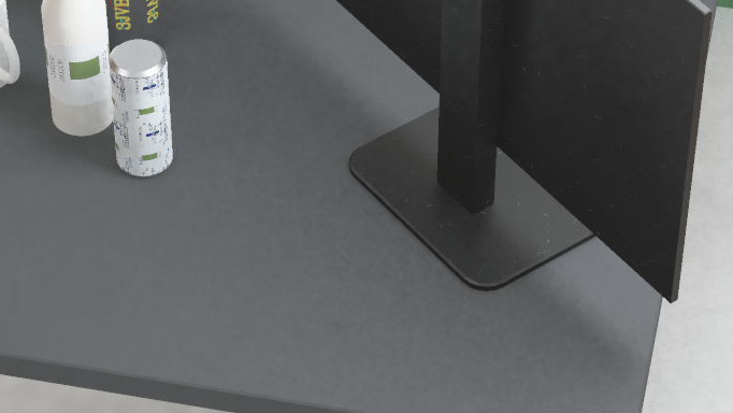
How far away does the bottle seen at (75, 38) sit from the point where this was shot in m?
around 2.6 metres
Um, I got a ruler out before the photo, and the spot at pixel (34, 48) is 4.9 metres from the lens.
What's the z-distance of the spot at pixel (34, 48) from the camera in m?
4.9 metres
